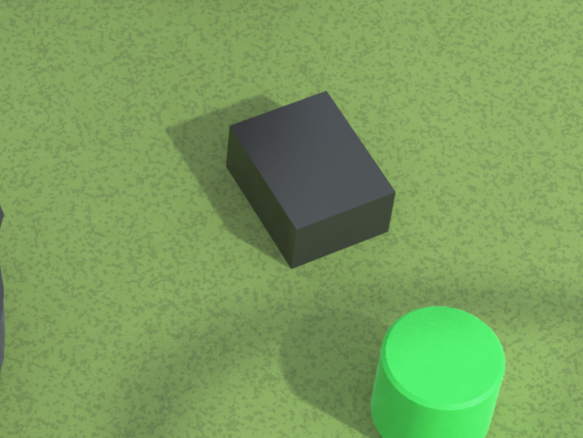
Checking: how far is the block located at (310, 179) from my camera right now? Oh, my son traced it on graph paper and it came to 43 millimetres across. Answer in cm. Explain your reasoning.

True size = 4.3 cm (given)
Edge pixels: (255, 212), (363, 144)
Size in the image = √((363 - 255)² + (212 - 144)²) = 128 px
Focal length ≈ 2330 px
Depth = focal length · true size / size in the image = 2330 · 4.3 / 128 = 78.3 cm
